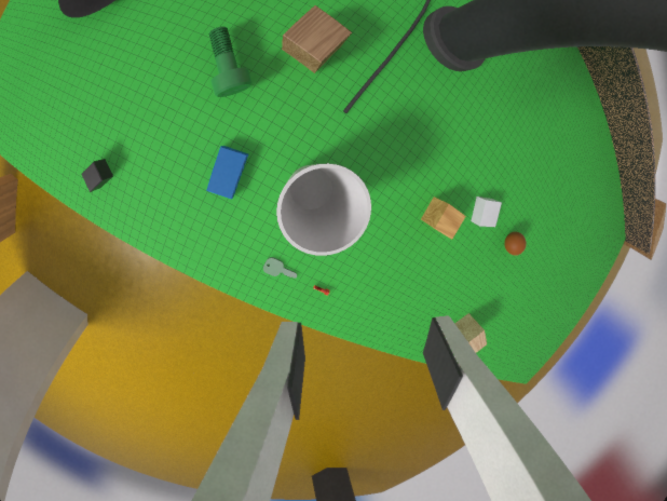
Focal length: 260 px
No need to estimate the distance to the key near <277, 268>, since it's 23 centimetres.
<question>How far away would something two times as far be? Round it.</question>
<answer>46 centimetres</answer>
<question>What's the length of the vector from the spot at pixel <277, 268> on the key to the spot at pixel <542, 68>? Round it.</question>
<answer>Around 39 centimetres</answer>
